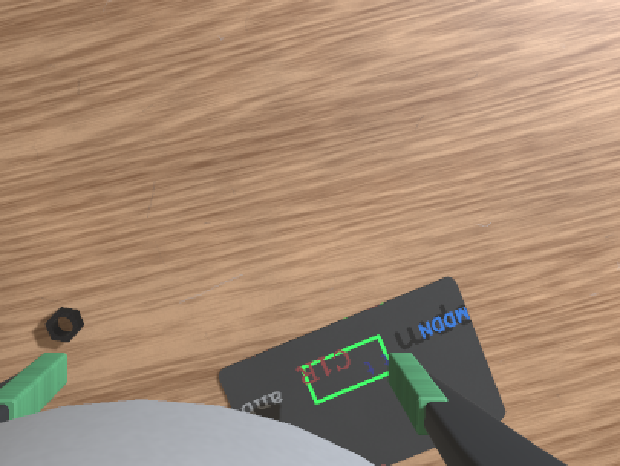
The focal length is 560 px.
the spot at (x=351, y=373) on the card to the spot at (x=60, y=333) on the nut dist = 3.8 inches
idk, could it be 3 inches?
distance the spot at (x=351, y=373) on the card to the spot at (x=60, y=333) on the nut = 3.8 inches
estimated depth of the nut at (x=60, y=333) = 7.2 inches
